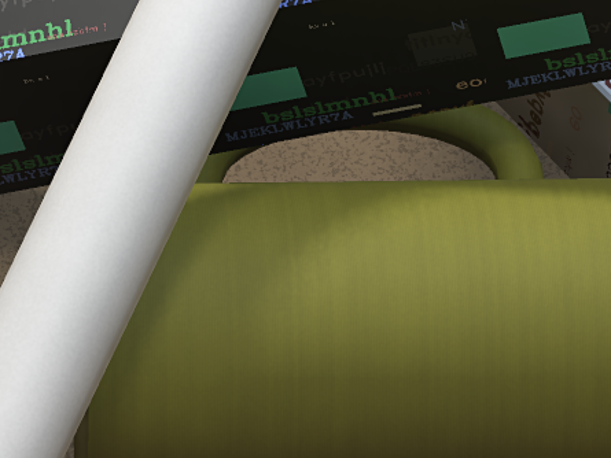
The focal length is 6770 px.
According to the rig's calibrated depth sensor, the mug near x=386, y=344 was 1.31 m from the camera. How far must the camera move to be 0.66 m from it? That would be 0.65 m.
